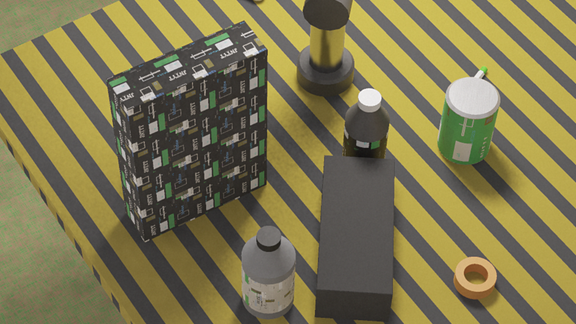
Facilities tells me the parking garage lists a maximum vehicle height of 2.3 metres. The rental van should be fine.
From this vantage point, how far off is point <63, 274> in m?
Approximately 2.59 metres.
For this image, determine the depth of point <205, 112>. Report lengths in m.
Approximately 1.56 metres.
